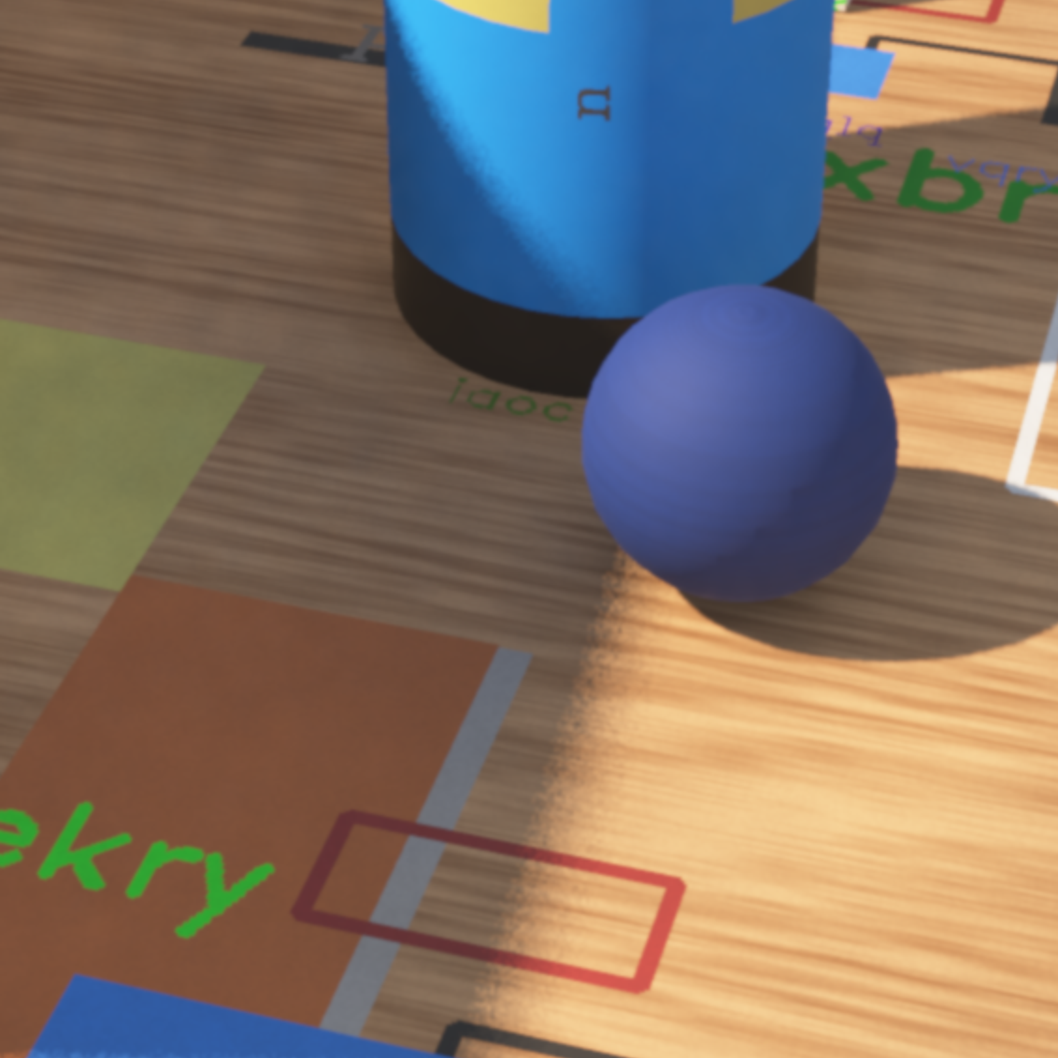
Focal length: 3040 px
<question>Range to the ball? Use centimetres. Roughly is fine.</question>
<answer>39</answer>
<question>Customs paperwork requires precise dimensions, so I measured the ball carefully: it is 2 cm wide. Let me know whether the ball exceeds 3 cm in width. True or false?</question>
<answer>False</answer>
